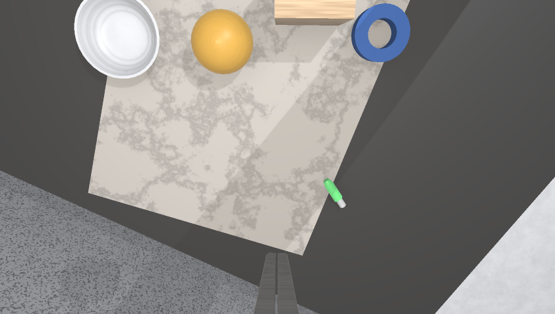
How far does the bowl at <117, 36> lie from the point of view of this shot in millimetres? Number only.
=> 377
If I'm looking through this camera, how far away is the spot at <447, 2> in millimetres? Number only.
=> 368
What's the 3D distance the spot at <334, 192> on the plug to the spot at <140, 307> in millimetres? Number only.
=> 451
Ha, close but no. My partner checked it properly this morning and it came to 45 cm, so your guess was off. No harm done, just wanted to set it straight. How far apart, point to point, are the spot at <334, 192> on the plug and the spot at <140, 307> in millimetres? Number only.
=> 450
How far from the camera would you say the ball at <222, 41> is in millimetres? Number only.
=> 318
